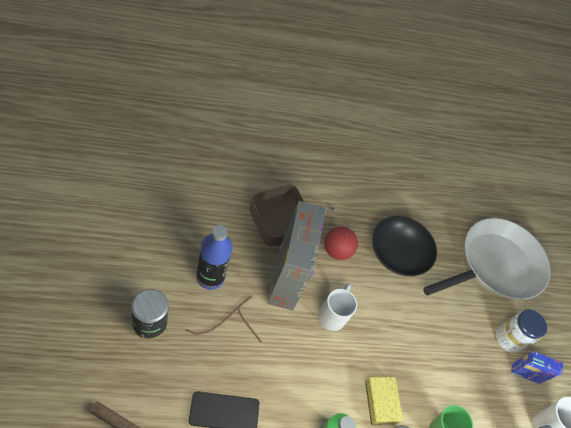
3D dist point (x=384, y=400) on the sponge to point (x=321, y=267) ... 349 mm
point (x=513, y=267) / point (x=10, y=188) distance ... 1297 mm
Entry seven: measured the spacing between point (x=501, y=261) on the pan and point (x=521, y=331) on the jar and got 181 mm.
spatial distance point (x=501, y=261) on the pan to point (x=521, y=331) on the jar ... 181 mm
